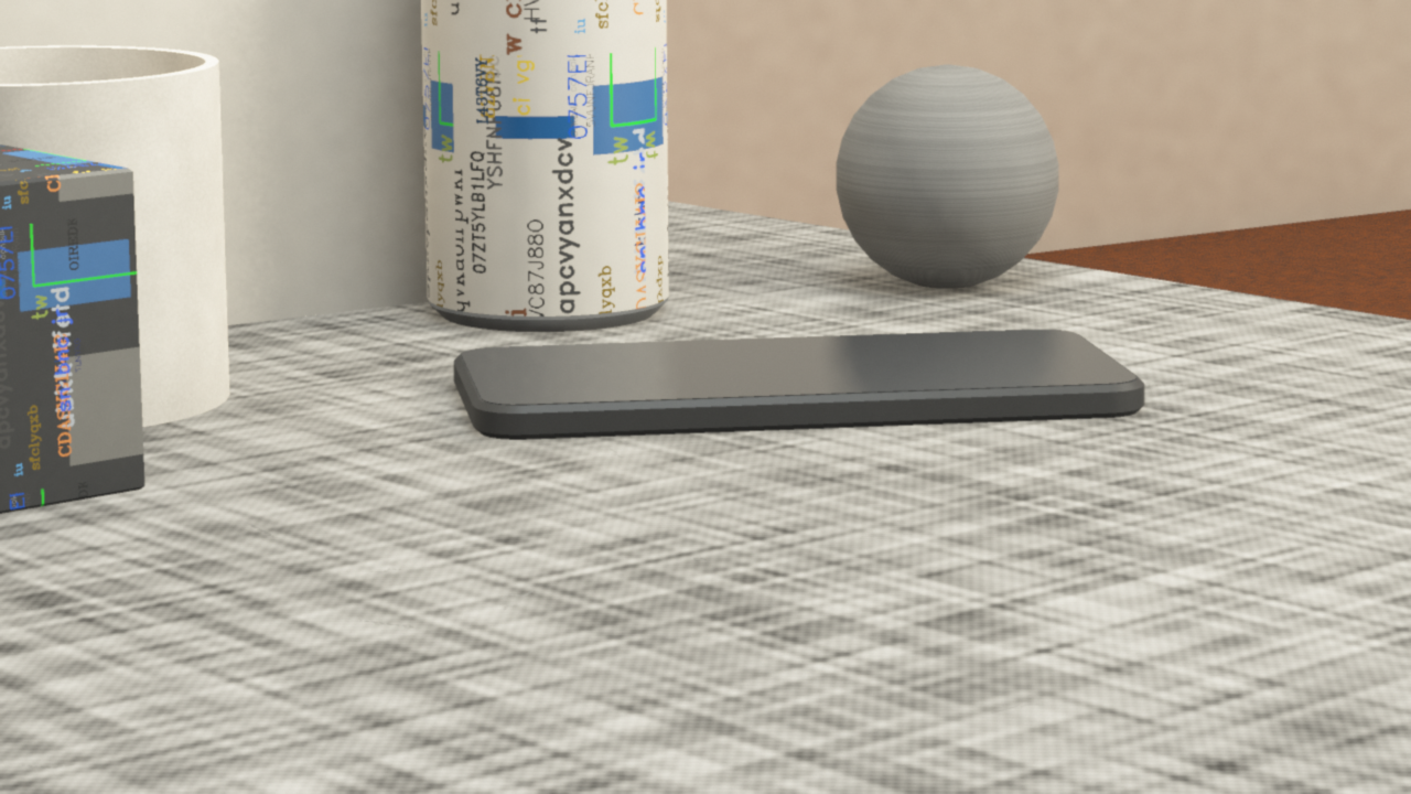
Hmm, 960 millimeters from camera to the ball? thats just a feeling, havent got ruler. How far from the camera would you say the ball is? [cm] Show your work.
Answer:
Physical size: about 6.2 cm
Edge pixels: (836, 176), (1058, 176)
Size in the image = 1058 - 836 = 222 px
Focal length: about 3670 px
Depth = focal length * physical size / size in the image = 3670 * 6.2 / 222 = 102.5 cm
